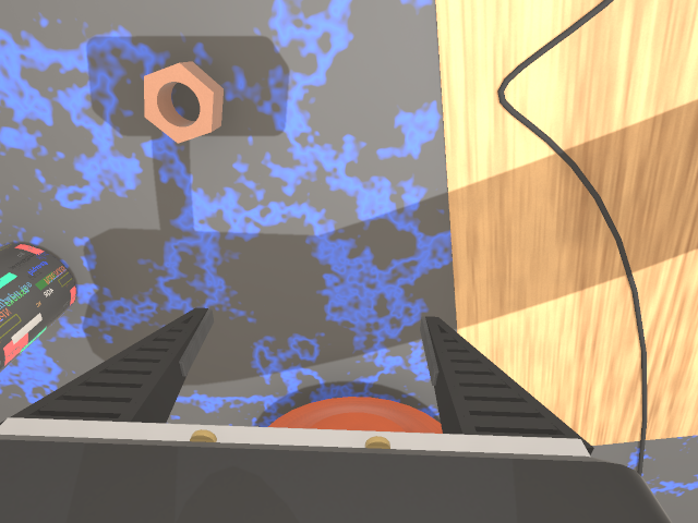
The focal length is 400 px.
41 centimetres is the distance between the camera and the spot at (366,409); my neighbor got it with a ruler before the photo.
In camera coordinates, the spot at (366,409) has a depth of 41 centimetres.
